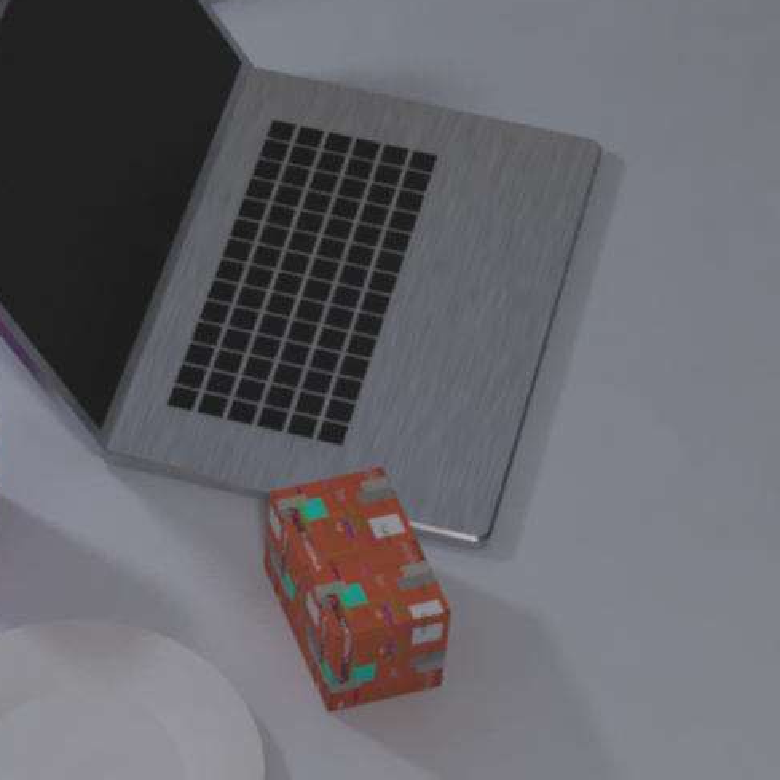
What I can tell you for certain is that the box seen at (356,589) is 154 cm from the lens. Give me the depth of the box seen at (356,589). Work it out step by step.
Distance = 154.0 cm, as given
Answer: 154.0 cm
